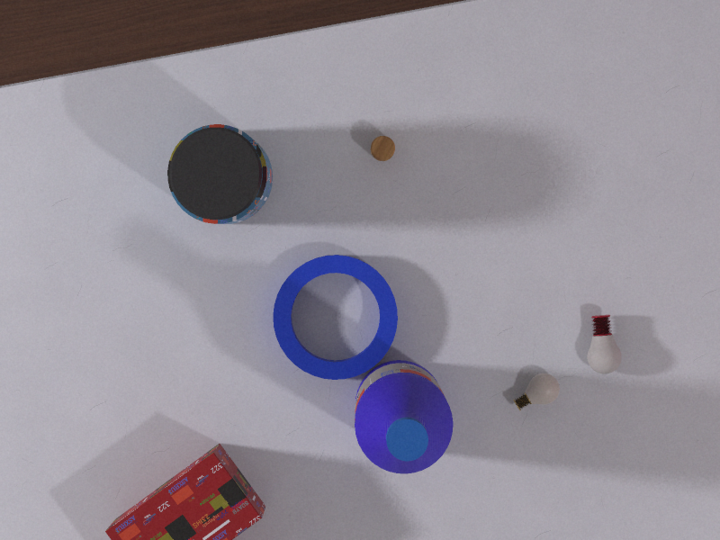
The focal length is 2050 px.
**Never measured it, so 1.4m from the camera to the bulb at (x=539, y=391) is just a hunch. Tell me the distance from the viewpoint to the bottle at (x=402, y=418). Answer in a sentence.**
The bottle at (x=402, y=418) sits 1.48m from the camera.

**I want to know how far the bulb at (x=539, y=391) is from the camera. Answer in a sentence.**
The bulb at (x=539, y=391) is at a depth of 1.74m.

